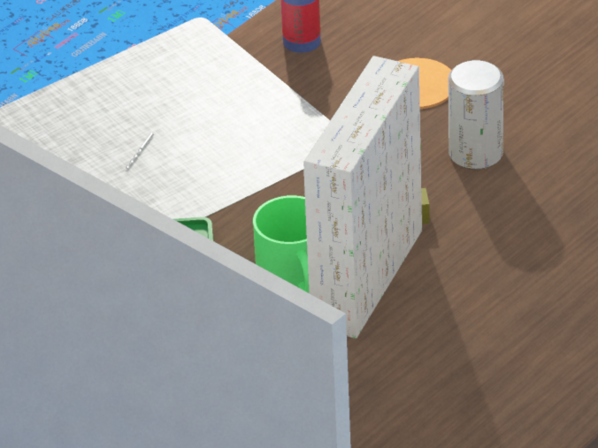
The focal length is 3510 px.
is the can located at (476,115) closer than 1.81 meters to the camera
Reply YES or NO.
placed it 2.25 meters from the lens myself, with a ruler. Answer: NO
